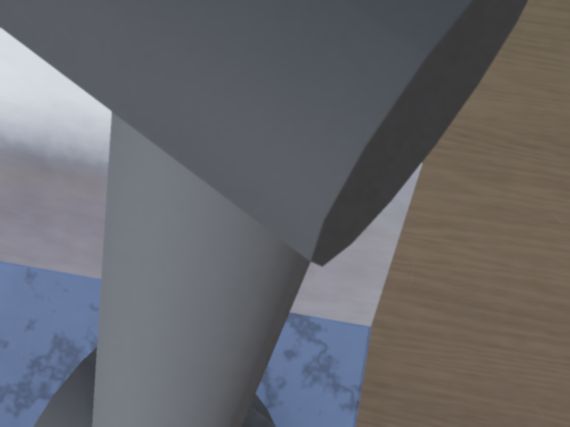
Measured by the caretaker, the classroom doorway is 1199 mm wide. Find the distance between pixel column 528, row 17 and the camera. Around 1436 mm.
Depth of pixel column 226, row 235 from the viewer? Around 273 mm.
